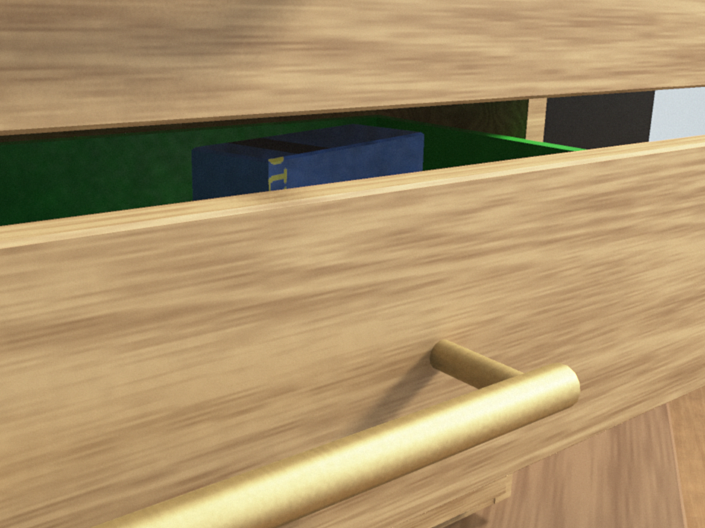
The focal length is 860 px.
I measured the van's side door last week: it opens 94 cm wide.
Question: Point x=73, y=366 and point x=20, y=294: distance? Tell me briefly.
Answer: It's about 1.7 cm.

